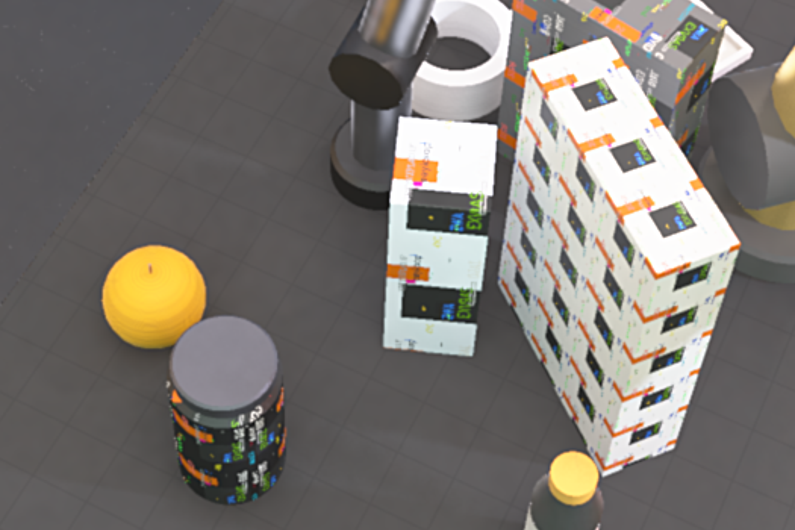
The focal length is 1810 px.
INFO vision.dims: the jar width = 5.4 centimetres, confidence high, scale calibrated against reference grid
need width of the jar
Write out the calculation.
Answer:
True size ≈ 5.4 cm (your figure)
No estimate is needed, so the answer is 5.4 cm.
